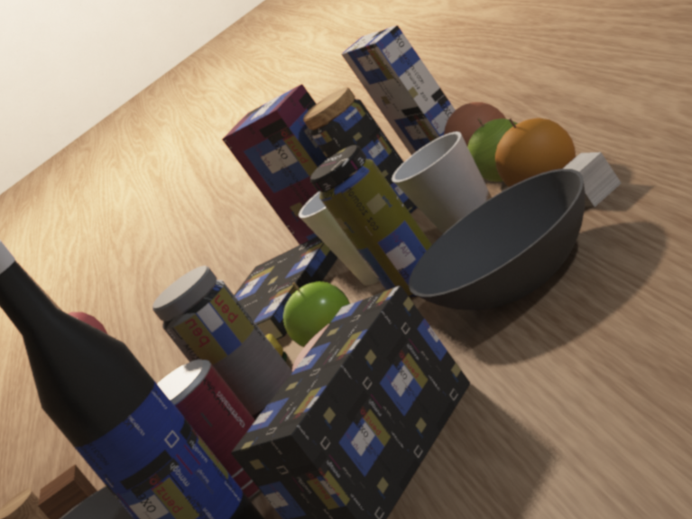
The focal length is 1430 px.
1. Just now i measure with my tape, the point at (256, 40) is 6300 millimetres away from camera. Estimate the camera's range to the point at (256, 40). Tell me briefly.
Measured from the camera, the point at (256, 40) is 6300 millimetres away.
